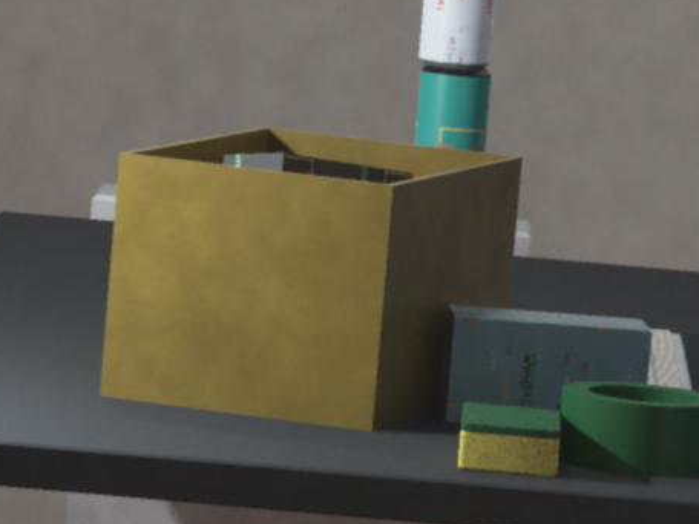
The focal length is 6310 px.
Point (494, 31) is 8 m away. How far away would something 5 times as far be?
40 m
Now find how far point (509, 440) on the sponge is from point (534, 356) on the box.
0.23 m
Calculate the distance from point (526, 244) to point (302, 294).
1.46 m
